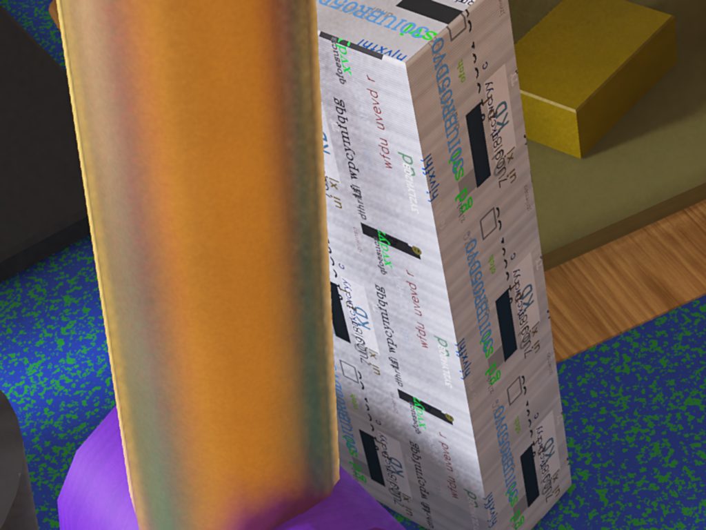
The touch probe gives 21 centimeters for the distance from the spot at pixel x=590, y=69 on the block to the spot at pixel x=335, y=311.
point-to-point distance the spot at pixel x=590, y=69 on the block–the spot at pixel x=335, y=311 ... 21 centimeters
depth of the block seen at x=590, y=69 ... 71 centimeters
